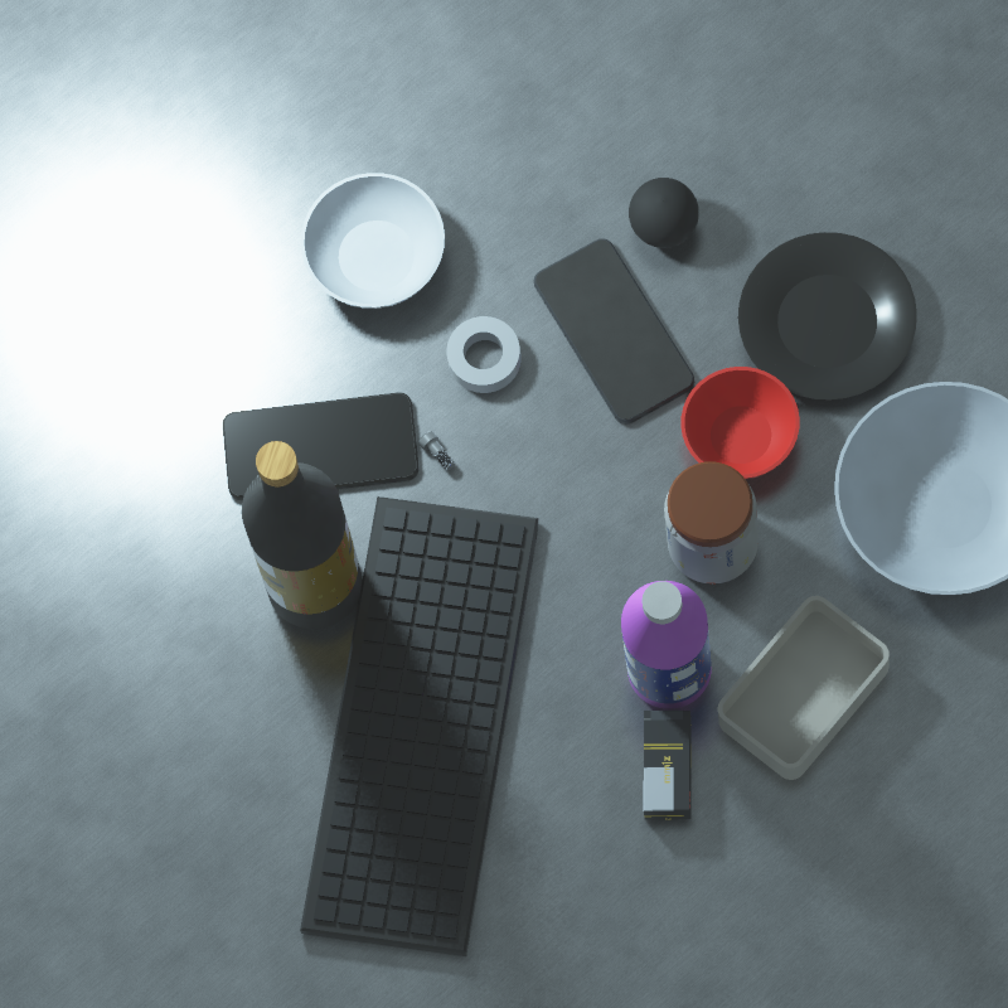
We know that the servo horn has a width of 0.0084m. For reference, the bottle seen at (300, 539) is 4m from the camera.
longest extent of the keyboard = 0.35m
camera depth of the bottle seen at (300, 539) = 4m
